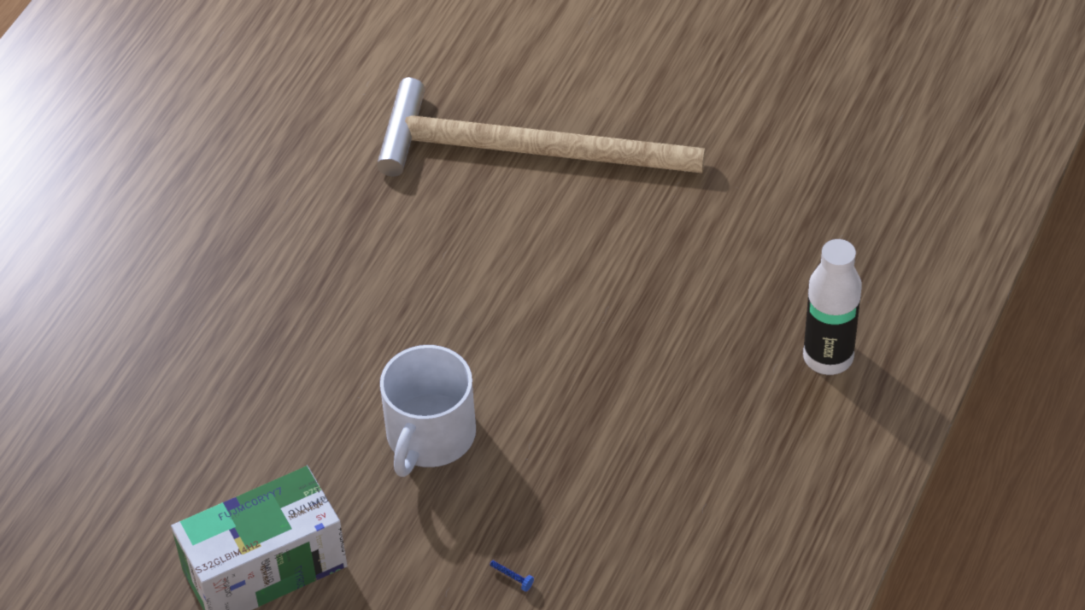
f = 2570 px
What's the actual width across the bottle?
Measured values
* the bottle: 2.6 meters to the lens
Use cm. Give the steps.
Depth ≈ 260.0 cm (from the question)
Edge pixels: (808, 304), (859, 309)
Size in pixels = √((859 - 808)² + (309 - 304)²) = 51 px
Actual size = depth × size in pixels / focal length = 260.0 × 51 / 2570 = 5.2 cm
